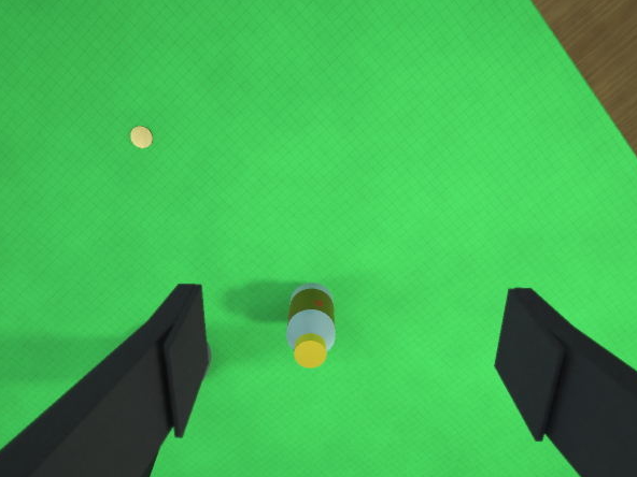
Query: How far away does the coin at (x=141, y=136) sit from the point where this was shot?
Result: 47 cm
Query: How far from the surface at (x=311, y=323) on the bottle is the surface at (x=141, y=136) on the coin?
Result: 25 cm
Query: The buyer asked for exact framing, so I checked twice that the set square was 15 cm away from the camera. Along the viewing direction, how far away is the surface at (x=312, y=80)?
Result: 46 cm
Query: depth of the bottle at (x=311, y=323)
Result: 46 cm
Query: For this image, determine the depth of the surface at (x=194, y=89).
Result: 46 cm
